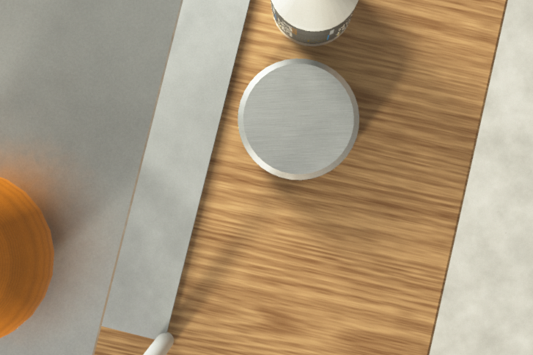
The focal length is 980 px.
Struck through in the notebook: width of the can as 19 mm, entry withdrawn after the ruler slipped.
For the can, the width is 84 mm.
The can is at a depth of 681 mm.
